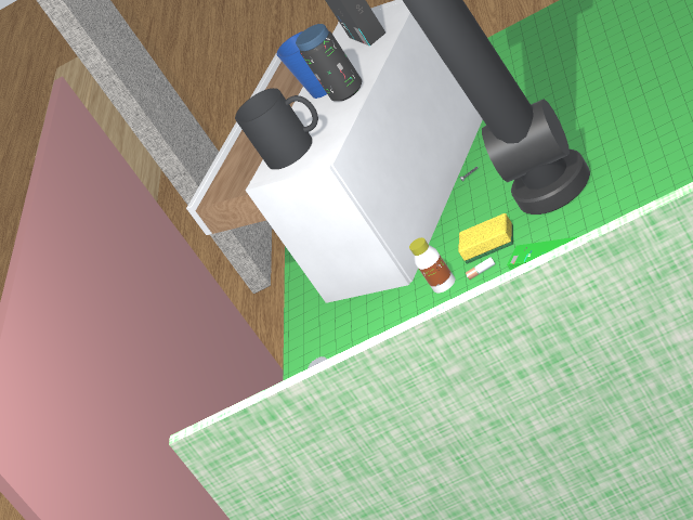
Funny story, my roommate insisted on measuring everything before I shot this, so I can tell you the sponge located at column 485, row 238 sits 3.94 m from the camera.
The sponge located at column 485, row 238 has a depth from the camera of 3.94 m.
